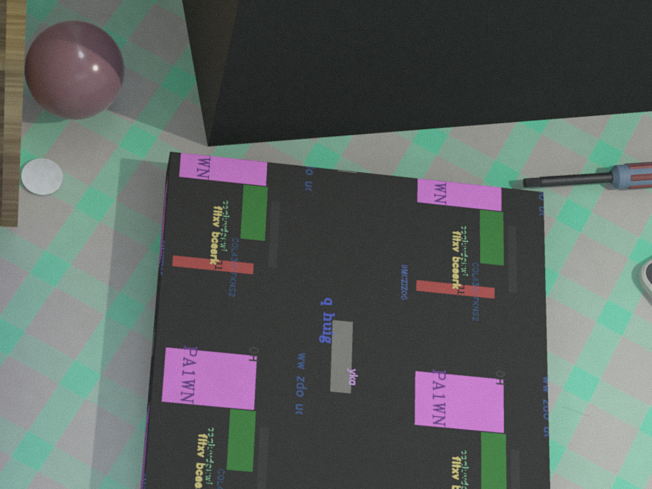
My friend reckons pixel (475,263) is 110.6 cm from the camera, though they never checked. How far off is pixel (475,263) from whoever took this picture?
107.9 cm
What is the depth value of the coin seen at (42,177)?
108.7 cm
